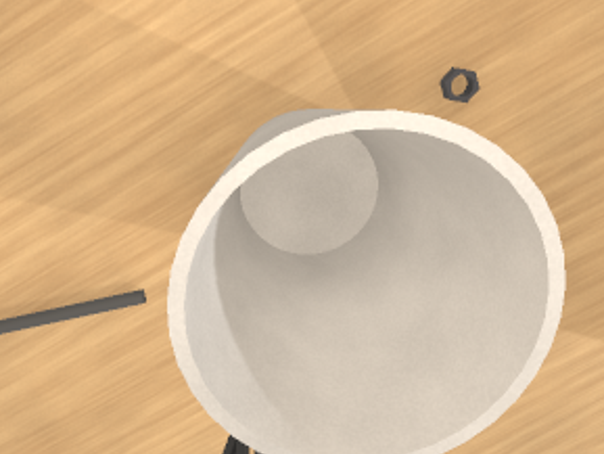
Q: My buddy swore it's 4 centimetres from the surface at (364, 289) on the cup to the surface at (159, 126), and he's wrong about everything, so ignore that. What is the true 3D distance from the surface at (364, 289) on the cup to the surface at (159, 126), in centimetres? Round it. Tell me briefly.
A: Estimated: 8 centimetres.
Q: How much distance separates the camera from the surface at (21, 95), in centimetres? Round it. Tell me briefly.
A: About 16 centimetres.
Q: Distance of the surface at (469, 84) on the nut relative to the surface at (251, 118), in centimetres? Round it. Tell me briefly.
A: Somewhere around 7 centimetres.
